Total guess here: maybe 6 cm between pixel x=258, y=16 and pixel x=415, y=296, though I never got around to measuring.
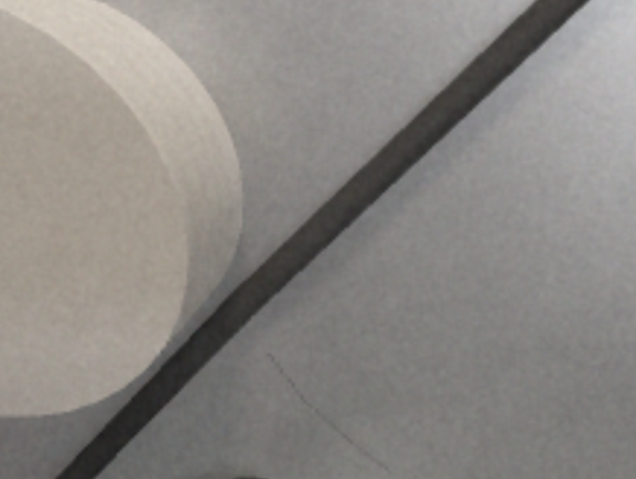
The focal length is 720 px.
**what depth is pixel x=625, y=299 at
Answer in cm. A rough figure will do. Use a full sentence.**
The depth of pixel x=625, y=299 is 10 cm.

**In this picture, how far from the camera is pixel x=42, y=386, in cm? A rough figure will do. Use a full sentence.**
Along the camera's viewing axis, pixel x=42, y=386 is 10 cm out.

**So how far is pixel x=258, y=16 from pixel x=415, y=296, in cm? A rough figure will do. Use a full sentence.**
The segment joining pixel x=258, y=16 and pixel x=415, y=296 has a length of 4 cm.

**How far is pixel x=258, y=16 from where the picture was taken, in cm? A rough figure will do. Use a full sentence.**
Pixel x=258, y=16 has a depth from the camera of 10 cm.

